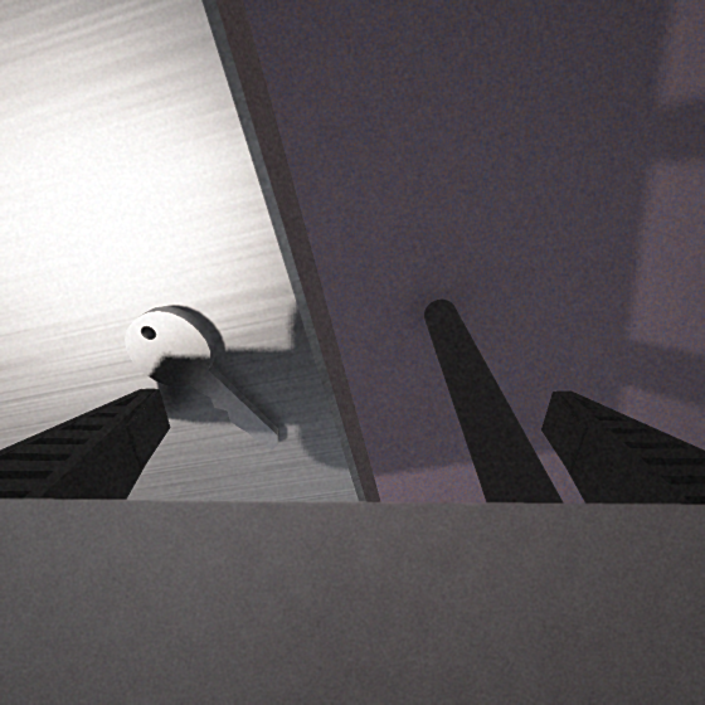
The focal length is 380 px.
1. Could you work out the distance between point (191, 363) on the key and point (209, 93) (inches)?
2.4 in
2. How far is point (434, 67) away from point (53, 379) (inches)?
37.9 in
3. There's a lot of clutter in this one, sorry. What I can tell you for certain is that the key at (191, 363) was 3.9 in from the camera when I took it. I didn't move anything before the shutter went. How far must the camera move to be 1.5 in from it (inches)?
2.4 in
